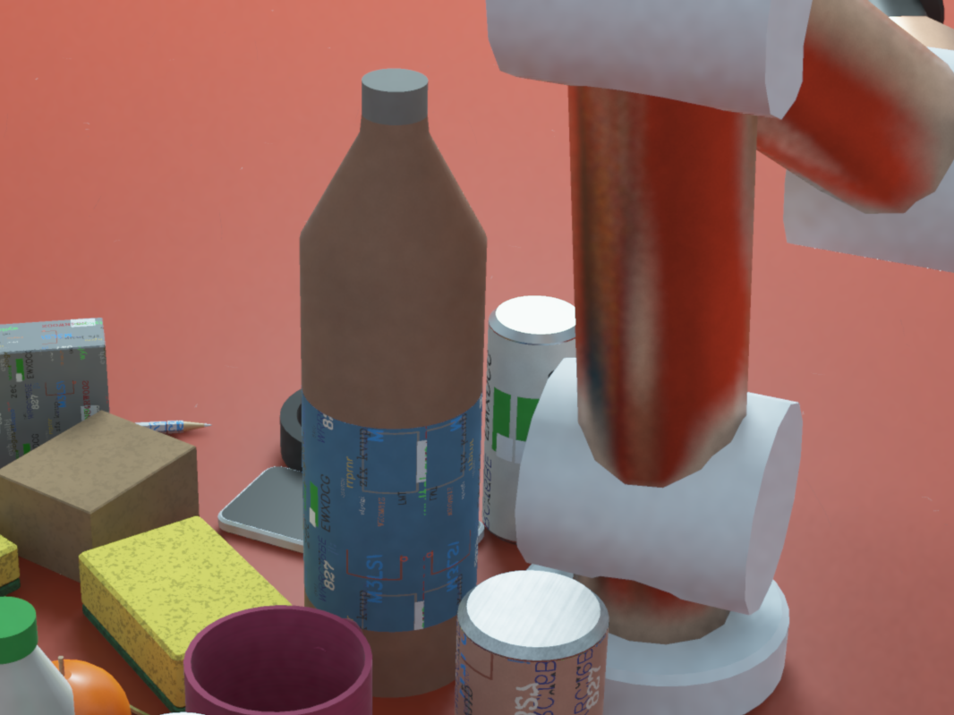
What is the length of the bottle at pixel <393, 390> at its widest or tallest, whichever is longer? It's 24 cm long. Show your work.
Actual size = 24.0 cm (given)
No estimate is needed, so the answer is 24.0 cm.
